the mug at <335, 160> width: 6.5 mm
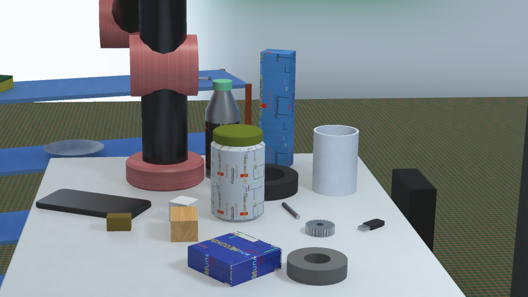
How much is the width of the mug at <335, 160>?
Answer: It looks closer to 6.5 centimetres, so I'd double-check that 6.5 mm.
